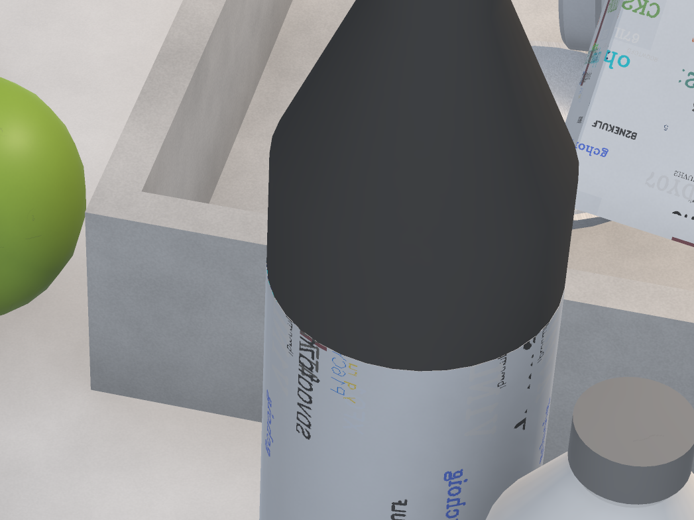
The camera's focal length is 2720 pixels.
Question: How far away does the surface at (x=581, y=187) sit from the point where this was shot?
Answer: I'd say 0.83 metres.

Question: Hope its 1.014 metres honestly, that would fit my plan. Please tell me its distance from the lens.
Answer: I'd say 0.83 metres.

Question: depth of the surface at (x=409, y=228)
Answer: 0.636 metres.

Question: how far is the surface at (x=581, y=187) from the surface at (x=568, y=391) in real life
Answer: That's roughly 0.063 metres.

